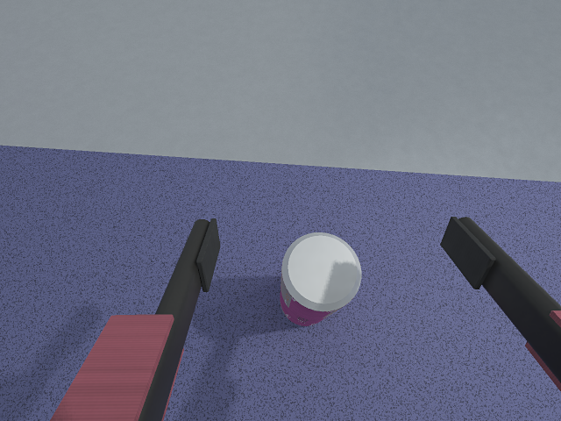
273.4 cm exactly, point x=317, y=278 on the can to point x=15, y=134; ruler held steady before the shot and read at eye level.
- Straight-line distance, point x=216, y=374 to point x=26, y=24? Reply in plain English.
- It comes to 375.5 cm.
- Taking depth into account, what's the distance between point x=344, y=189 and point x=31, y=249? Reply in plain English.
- It comes to 50.6 cm.
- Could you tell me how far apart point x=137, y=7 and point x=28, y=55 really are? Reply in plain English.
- I get 106.7 cm.
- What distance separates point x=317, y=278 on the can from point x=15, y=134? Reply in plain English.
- It's 273.4 cm.
